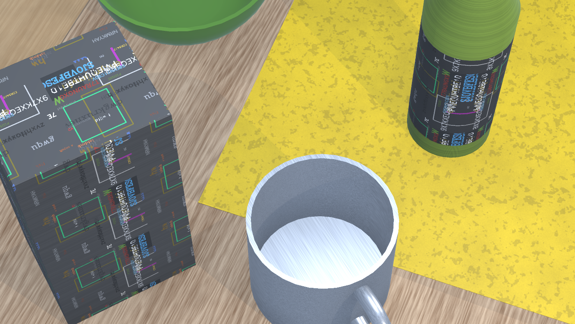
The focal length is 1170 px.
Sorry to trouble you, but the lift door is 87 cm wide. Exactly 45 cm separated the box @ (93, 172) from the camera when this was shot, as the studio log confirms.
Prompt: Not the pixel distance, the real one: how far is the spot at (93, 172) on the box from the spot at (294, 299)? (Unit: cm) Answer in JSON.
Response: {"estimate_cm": 11}

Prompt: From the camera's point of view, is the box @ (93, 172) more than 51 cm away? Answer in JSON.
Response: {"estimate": false}

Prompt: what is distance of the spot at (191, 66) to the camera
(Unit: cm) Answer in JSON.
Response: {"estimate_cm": 62}

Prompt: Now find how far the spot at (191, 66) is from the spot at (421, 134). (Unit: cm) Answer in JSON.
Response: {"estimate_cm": 13}

